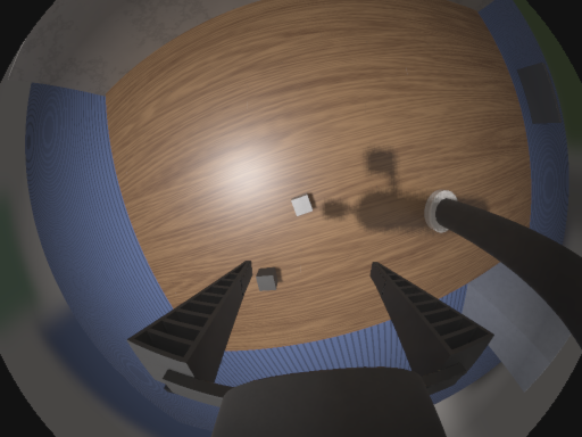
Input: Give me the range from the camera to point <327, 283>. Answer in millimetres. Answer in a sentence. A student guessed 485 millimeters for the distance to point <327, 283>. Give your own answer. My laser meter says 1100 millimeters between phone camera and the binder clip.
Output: It's 397 millimeters away.
